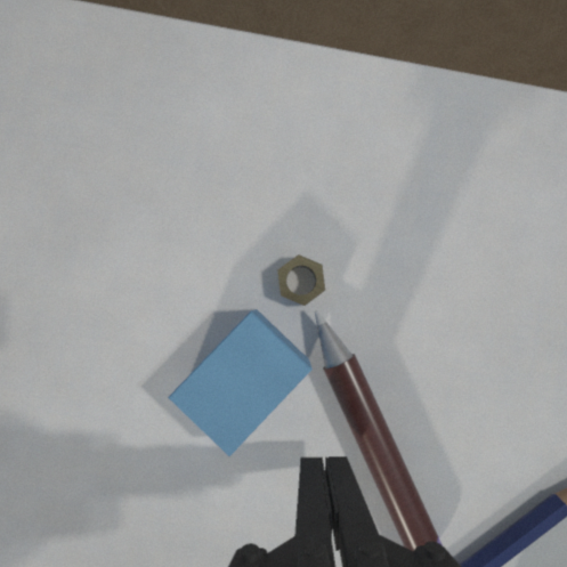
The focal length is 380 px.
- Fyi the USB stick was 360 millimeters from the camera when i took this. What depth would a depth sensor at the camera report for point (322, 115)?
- 173 millimeters
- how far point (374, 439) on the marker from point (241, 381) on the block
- 60 millimeters
